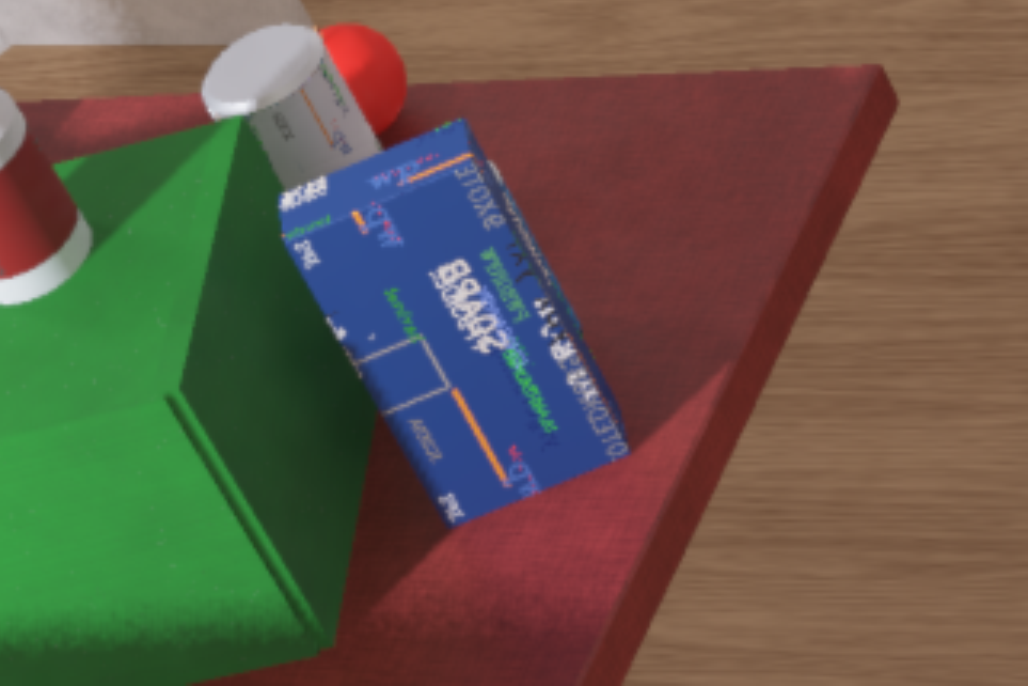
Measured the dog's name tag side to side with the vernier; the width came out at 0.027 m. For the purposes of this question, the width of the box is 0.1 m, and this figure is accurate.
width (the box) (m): 0.1
